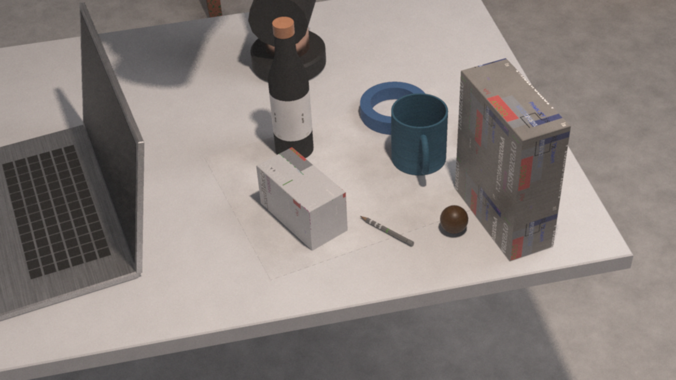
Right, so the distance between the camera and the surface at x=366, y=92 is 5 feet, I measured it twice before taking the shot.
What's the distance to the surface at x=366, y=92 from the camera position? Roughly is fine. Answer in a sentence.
That's given as 5 feet.
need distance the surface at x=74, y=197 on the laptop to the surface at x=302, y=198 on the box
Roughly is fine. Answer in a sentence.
I get 1 foot.
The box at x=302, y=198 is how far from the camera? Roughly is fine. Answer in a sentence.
The depth is 4 feet.
